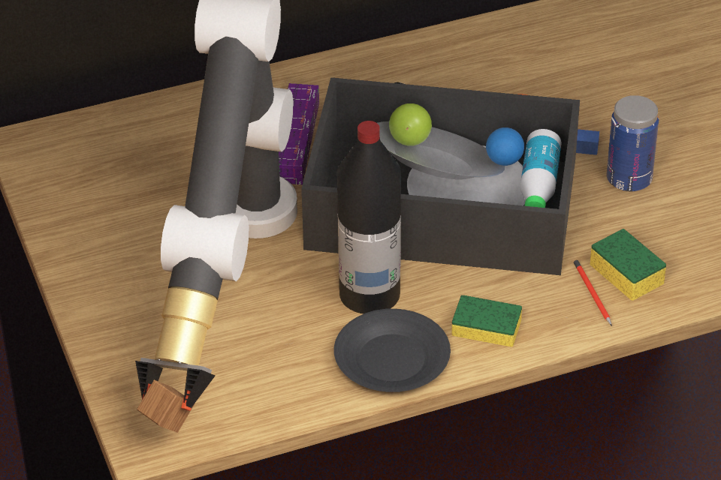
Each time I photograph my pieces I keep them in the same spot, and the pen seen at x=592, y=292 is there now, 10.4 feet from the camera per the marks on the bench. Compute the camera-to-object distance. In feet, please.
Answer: That's 10.4 feet.
